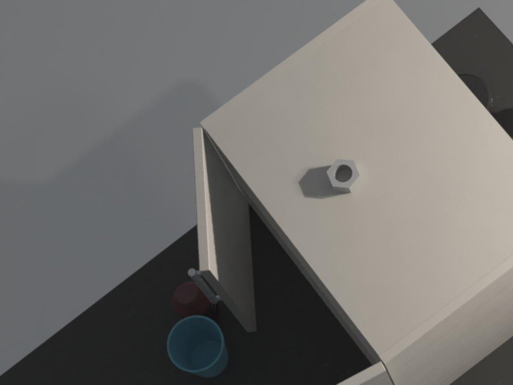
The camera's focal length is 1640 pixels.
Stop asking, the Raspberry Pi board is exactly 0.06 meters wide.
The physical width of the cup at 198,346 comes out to 0.09 meters.
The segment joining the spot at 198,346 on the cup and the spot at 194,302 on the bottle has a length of 0.11 meters.
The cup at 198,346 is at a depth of 2.48 meters.
